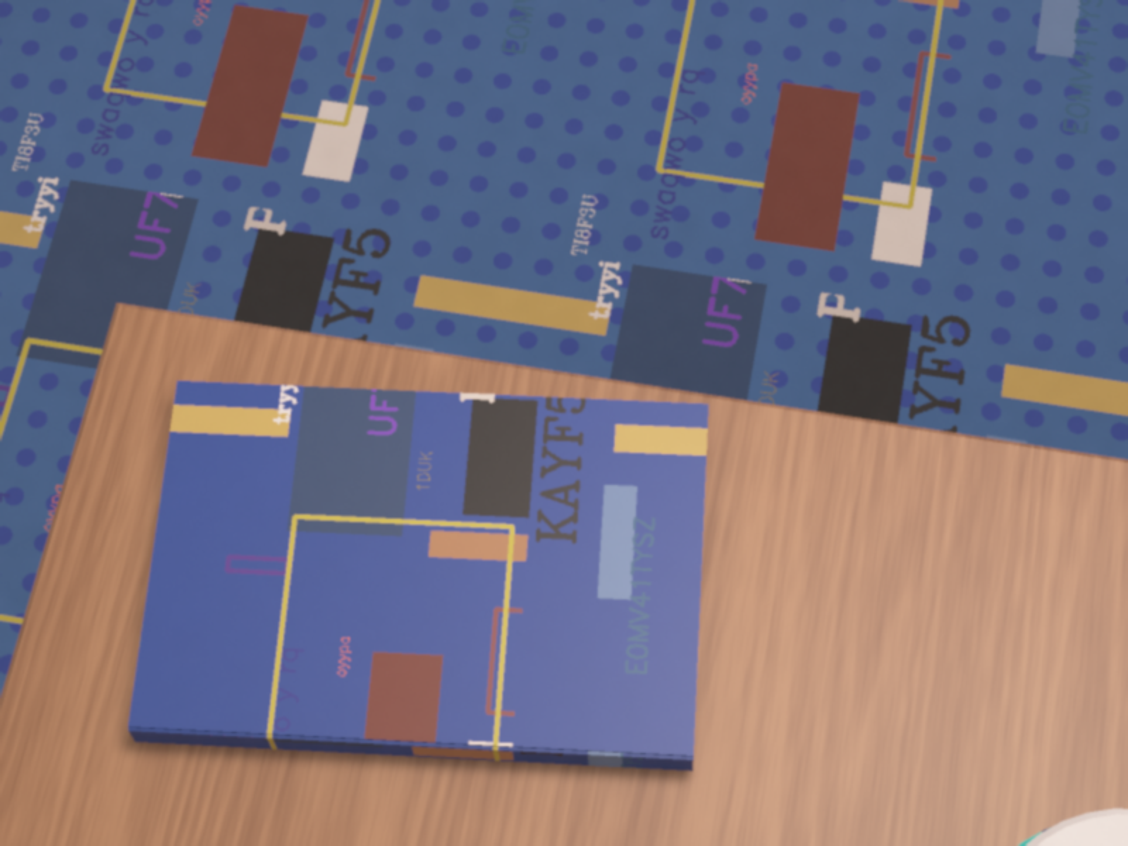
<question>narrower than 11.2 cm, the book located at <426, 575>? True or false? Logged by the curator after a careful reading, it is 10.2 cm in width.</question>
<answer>True.</answer>
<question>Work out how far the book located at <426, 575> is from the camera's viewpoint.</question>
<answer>About 66.2 cm.</answer>
